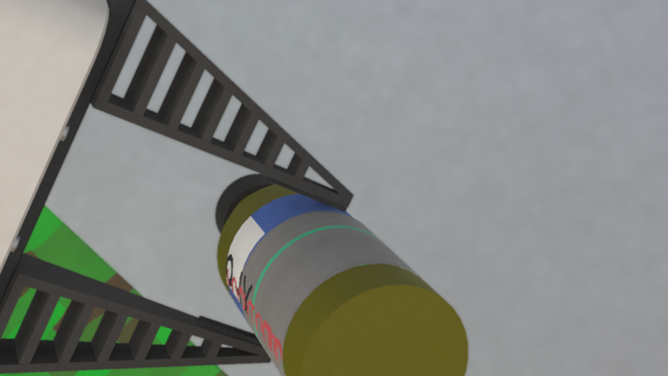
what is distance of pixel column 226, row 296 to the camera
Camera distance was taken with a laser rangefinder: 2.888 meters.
The camera is 2.888 meters from pixel column 226, row 296.
